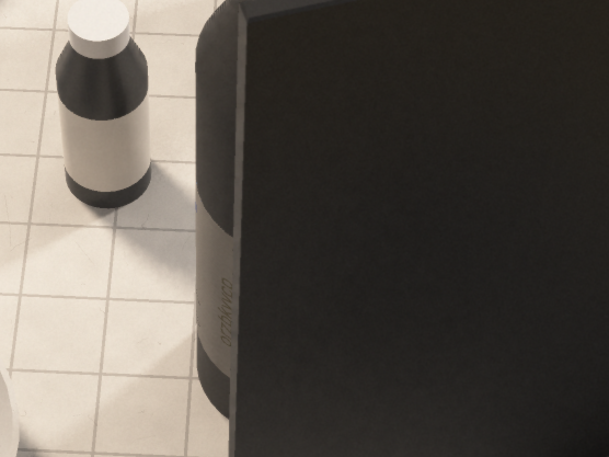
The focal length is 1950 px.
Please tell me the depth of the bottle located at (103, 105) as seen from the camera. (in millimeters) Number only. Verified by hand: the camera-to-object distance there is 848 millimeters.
848
